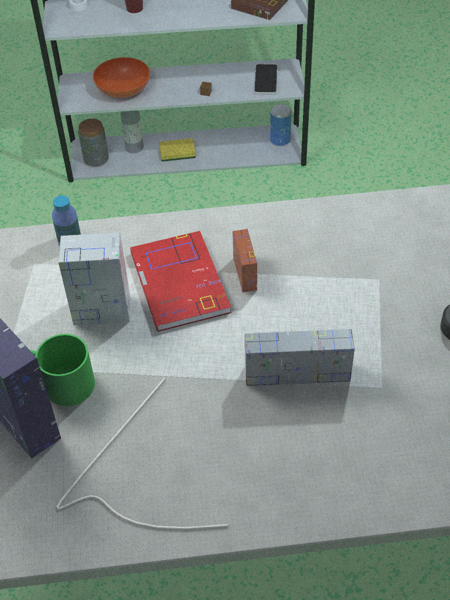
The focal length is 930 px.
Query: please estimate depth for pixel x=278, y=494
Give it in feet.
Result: 4.6 ft
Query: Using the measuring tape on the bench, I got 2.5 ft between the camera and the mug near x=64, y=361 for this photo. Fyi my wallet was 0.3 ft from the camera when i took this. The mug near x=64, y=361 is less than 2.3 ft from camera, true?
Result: No
